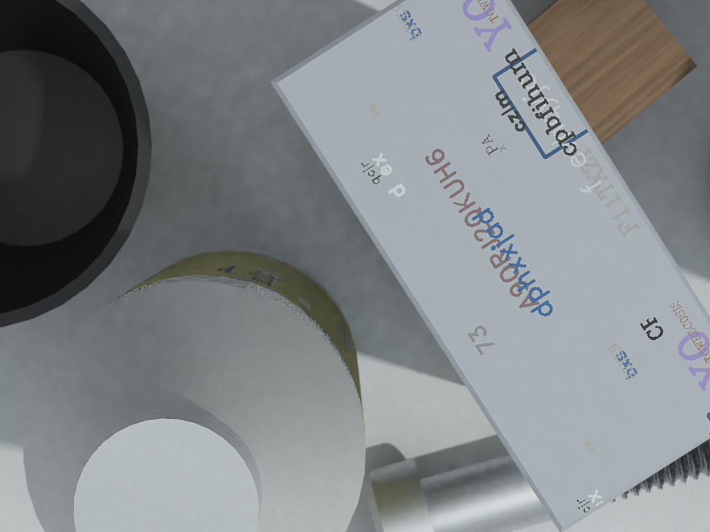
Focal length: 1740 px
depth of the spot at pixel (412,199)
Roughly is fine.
Approximately 28 cm.
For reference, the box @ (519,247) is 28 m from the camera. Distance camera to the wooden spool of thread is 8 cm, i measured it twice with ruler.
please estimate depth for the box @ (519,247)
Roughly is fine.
About 28 cm, going by the photo. Is 28 m a typo?
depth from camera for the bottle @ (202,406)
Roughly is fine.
Approximately 30 cm.
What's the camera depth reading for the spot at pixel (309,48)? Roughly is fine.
Approximately 46 cm.
